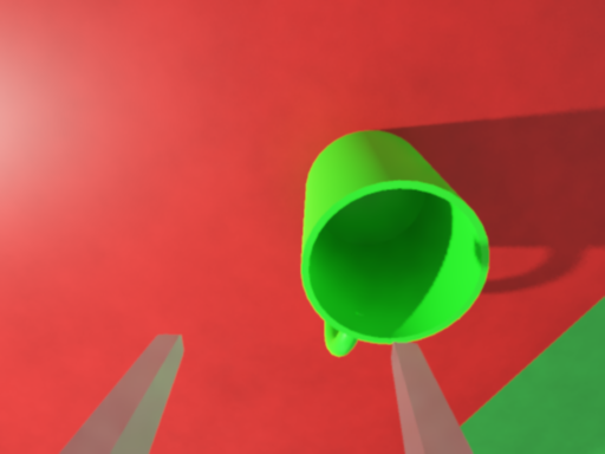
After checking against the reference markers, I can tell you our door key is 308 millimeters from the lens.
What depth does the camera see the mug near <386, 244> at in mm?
The mug near <386, 244> sits about 266 millimeters away.

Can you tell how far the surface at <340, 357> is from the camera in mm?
315 millimeters, roughly.

